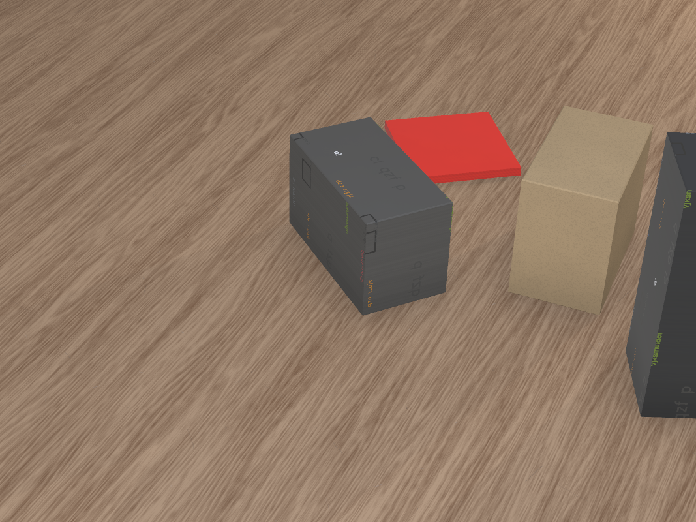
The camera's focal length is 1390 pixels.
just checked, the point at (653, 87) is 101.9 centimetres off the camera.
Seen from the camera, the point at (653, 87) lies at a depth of 101.9 centimetres.
